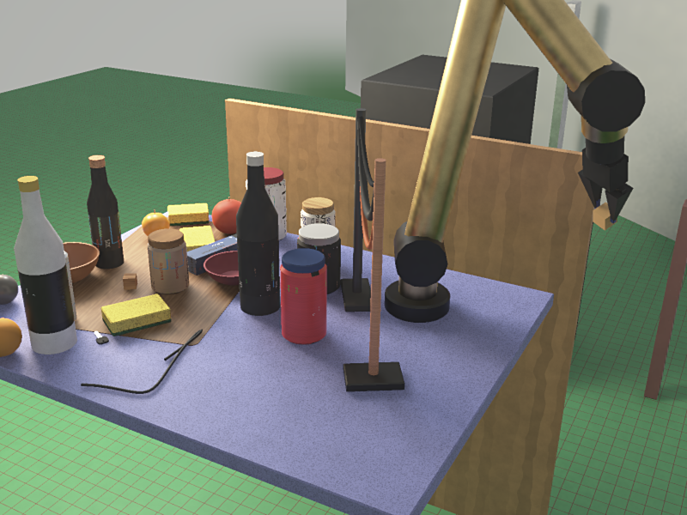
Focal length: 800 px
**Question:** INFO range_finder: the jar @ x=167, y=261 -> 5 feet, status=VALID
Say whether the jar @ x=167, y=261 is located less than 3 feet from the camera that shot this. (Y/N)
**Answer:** N

